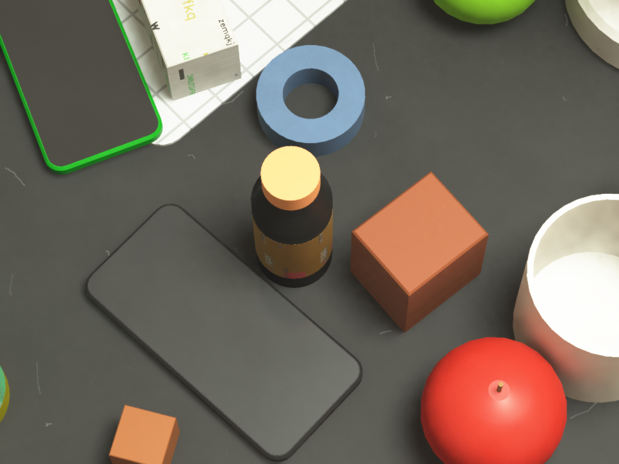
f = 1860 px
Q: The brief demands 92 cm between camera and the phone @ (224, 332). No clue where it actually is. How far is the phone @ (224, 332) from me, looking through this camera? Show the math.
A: Actual size ≈ 7.3 cm
Edge pixels: (179, 379), (267, 282)
Size in pixels = √((267 - 179)² + (379 - 282)²) = 131 px
Distance = focal length × actual size / size in pixels = 1860 × 7.3 / 131 = 103.6 cm
